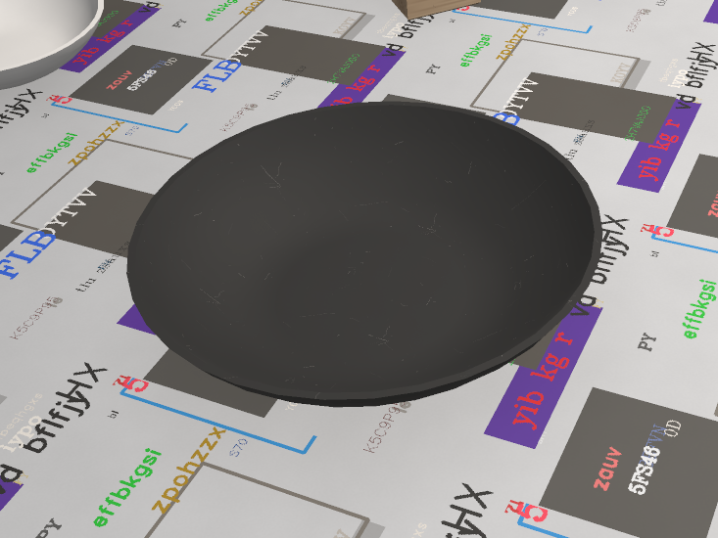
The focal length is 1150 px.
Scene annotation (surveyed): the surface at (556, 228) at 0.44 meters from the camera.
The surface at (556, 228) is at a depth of 0.44 meters.
